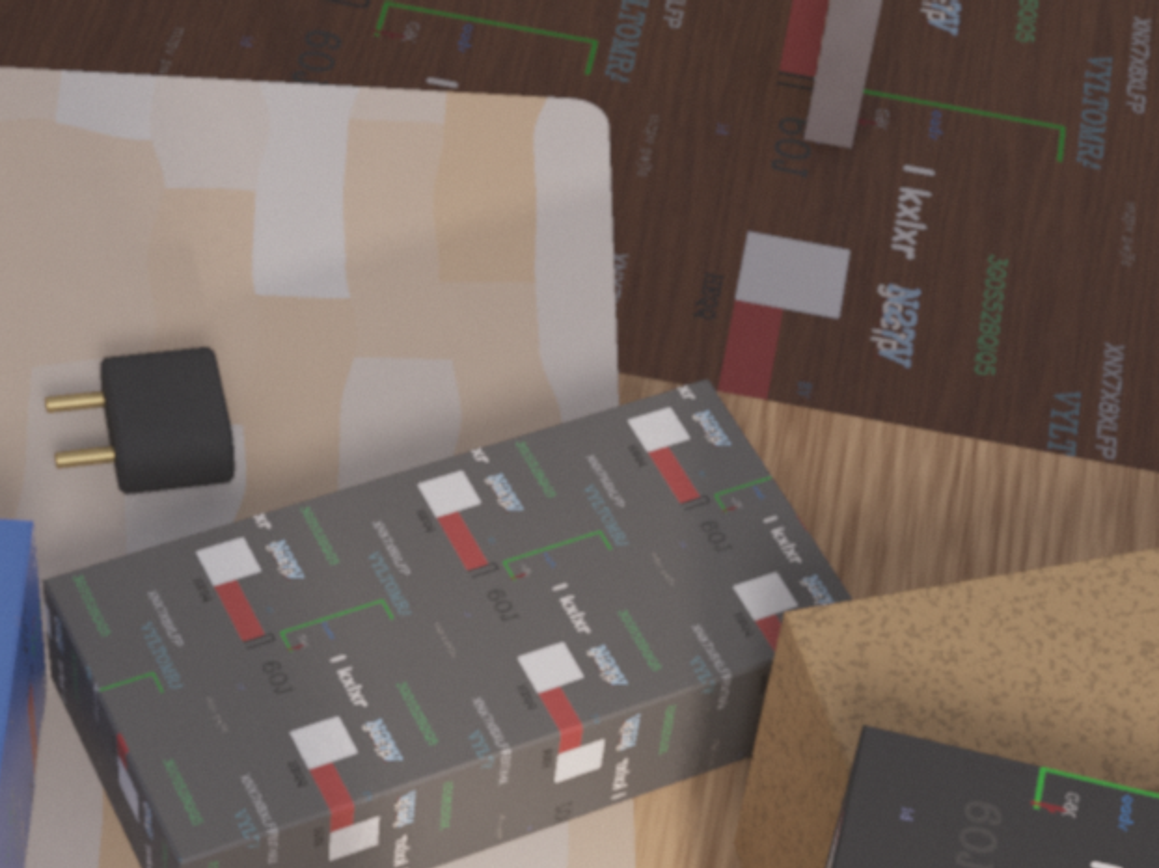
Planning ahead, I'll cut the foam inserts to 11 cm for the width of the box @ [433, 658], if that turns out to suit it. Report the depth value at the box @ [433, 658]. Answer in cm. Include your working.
True size ≈ 9.5 cm
Endpoints: (393, 473), (521, 836)
Apparent size = √((521 - 393)² + (836 - 473)²) = 385 px
Focal length ≈ 3100 px
Distance = focal length · true size / apparent size = 3100 · 9.5 / 385 = 76.5 cm
